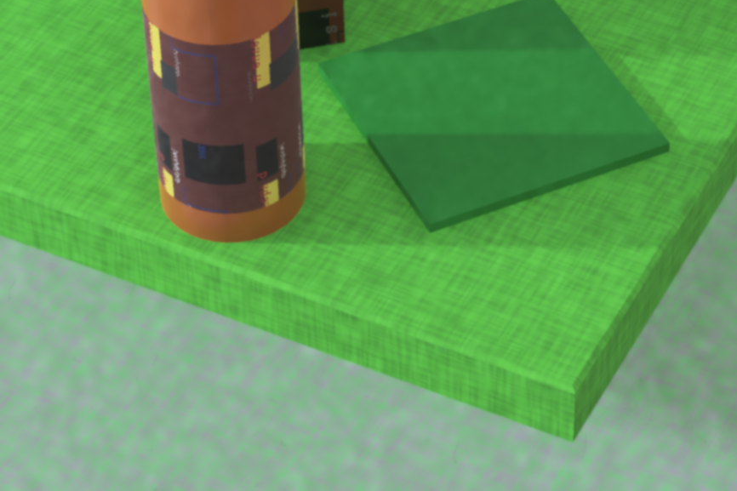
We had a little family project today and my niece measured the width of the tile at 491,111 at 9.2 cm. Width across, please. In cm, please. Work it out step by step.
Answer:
Actual span ≈ 9.2 cm, as given
Answer: 9.2 cm
